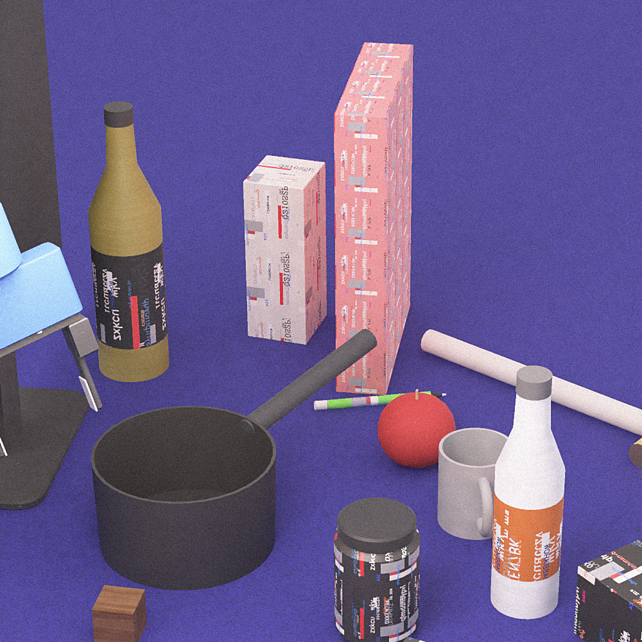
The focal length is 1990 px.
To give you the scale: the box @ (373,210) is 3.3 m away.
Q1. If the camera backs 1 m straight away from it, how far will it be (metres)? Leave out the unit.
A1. 4.3

